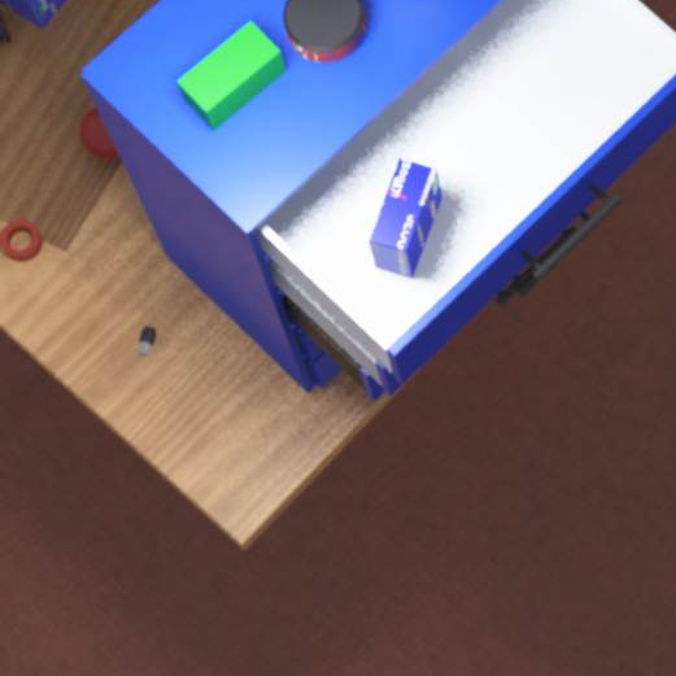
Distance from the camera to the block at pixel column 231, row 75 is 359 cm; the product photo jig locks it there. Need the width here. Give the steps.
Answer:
Depth = 359.0 cm (your figure)
Edges: (213, 53), (251, 99)
Size in the image = √((251 - 213)² + (99 - 53)²) = 60 px
Focal length ≈ 2670 px
Actual size = depth · size in the image / focal length = 359.0 · 60 / 2670 = 8.1 cm
